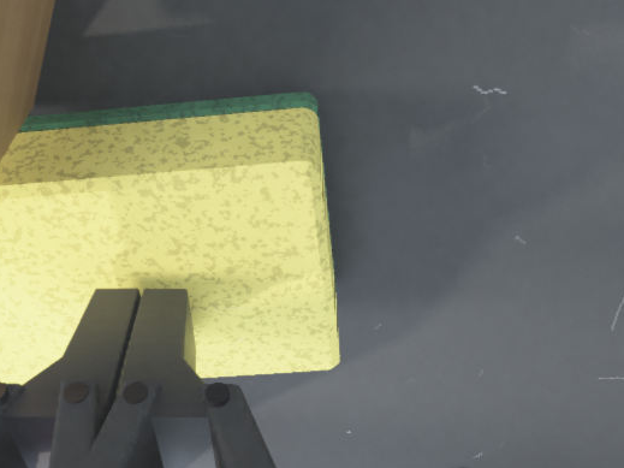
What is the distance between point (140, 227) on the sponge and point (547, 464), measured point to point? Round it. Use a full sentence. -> The vector from point (140, 227) on the sponge to point (547, 464) has a length of 0.22 m.
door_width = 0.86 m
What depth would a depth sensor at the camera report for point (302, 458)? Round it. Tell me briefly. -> The camera is separated from point (302, 458) by 0.26 m.
